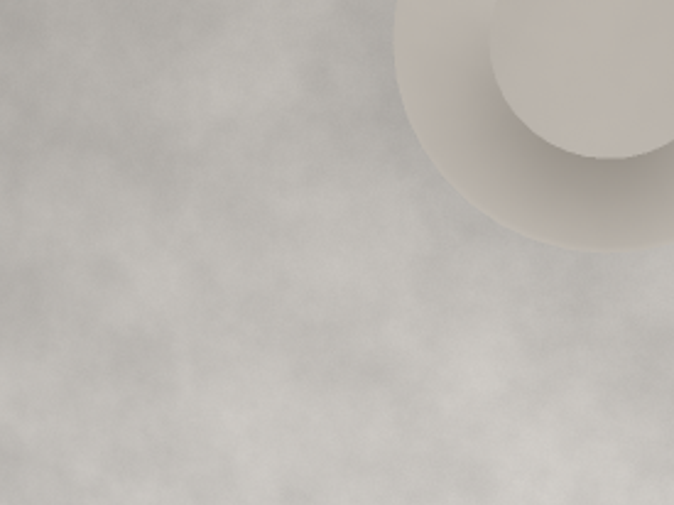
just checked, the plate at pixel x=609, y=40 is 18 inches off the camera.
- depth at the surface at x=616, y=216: 18 inches.
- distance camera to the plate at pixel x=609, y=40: 18 inches.
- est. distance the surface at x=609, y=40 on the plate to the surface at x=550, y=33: 1 inch.
